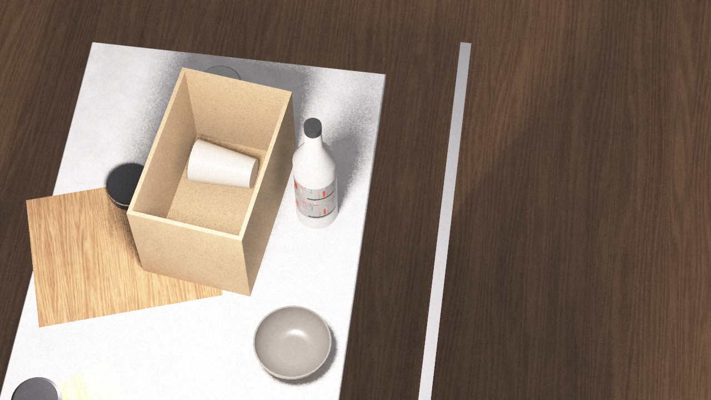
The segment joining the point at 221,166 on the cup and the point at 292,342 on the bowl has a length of 0.35 m.
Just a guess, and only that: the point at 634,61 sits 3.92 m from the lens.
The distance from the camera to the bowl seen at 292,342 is 2.57 m.
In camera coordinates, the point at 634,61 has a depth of 3.7 m.
